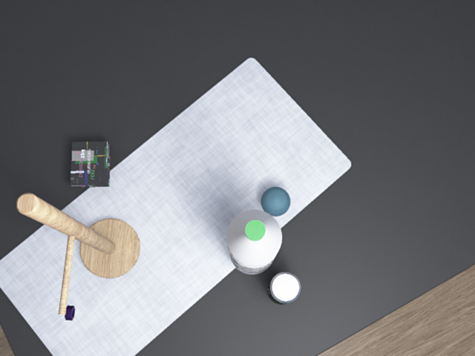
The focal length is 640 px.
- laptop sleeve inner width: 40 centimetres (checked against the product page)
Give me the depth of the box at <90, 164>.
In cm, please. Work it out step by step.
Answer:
True size ≈ 7.4 cm
Edge pixels: (71, 164), (109, 164)
Size in pixels = 109 − 71 = 38 px
Depth = focal length × true size ÷ size in pixels = 640 × 7.4 ÷ 38 = 124.6 cm
